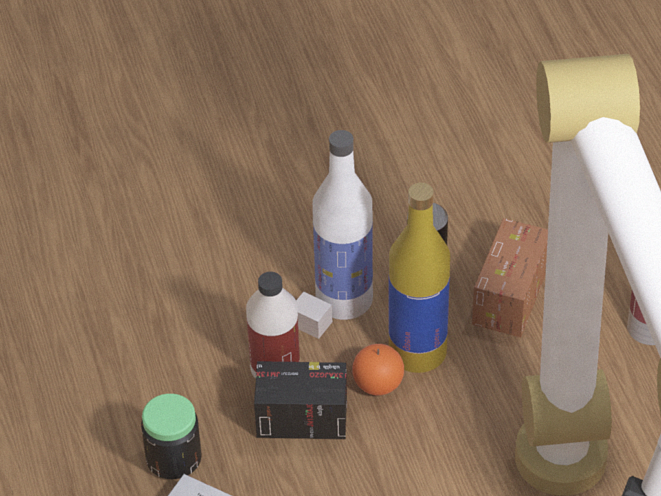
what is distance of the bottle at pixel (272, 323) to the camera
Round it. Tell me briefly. Close to 263 cm.
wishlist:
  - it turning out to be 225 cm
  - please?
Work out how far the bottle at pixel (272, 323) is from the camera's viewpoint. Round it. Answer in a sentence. I'd estimate 263 cm.
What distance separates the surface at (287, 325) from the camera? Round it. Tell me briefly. 264 cm, roughly.
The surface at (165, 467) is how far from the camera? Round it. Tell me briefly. Approximately 260 cm.
